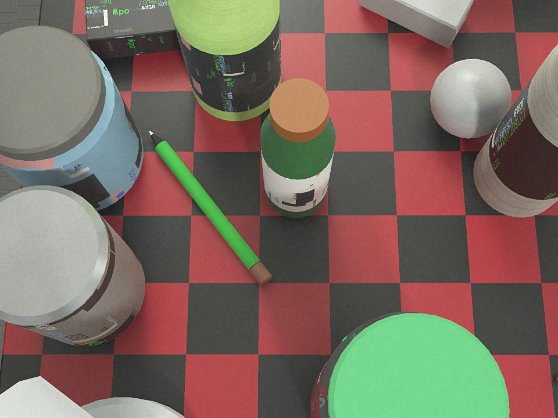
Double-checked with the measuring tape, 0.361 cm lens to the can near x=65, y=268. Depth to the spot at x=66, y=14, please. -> 0.528 m.
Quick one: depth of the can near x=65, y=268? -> 0.361 cm can't be right. It looks like about 0.361 m.
